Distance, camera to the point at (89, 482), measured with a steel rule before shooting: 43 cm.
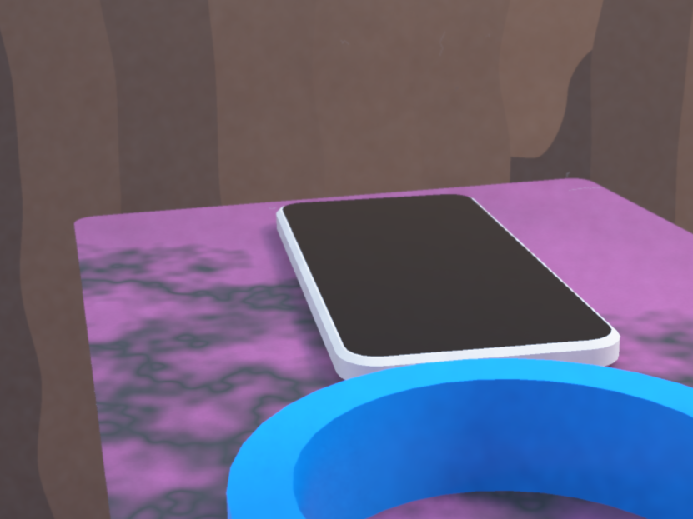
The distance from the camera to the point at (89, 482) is 43 cm.
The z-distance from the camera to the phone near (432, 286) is 24 cm.
